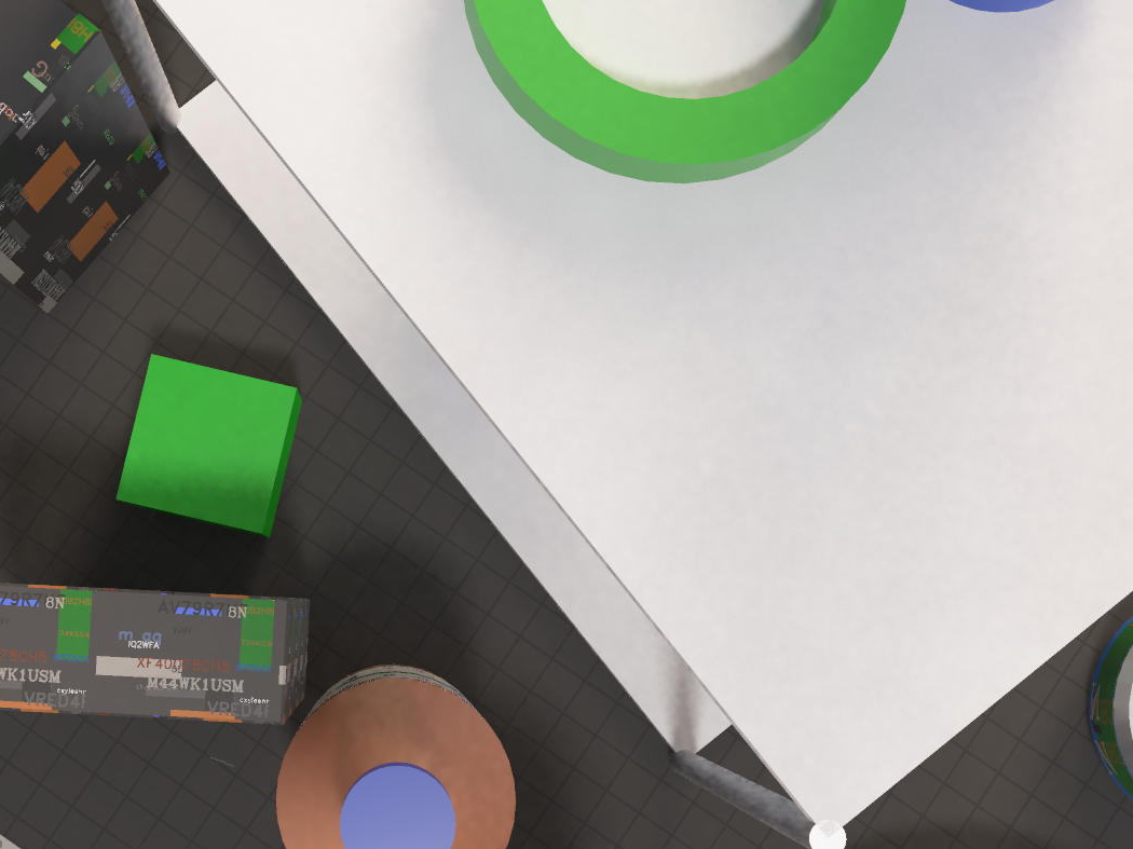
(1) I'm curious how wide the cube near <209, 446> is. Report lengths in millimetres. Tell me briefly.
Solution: Edge to edge, the cube near <209, 446> spans 53 millimetres.
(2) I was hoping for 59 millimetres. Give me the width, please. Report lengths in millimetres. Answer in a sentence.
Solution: The physical width of the cube near <209, 446> comes out to 53 millimetres.
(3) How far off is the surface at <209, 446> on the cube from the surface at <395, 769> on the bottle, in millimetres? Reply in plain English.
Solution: Straight-line distance, the surface at <395, 769> on the bottle to the surface at <209, 446> on the cube: 207 millimetres.
